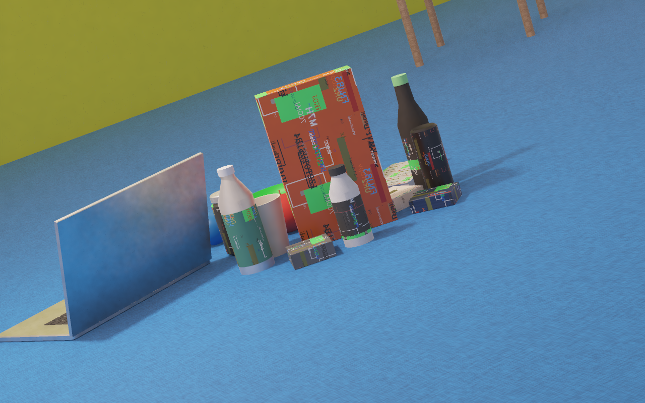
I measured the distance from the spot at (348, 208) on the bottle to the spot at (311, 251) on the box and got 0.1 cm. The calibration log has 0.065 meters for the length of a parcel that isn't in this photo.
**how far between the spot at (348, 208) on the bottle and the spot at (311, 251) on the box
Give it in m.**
I think there's been a mix-up: it looks like 0.1 meters, not 0.1 cm.

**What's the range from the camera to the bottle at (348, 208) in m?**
~2.28 meters.

